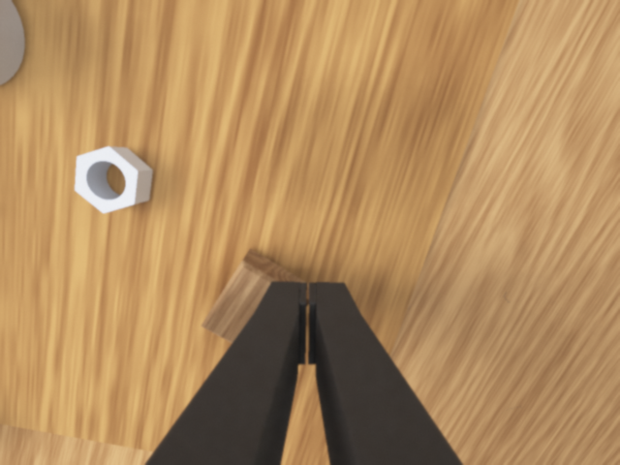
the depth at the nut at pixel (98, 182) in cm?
The scene depth at the nut at pixel (98, 182) is 10.3 cm.
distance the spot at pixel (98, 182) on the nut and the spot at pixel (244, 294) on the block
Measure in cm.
The Euclidean distance from the spot at pixel (98, 182) on the nut to the spot at pixel (244, 294) on the block measures 6.4 cm.
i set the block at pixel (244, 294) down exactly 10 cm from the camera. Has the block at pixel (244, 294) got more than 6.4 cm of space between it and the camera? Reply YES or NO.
YES
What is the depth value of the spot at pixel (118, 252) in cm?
The spot at pixel (118, 252) is at a depth of 11.3 cm.
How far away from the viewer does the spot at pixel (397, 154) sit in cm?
The z-distance from the camera to the spot at pixel (397, 154) is 10.6 cm.
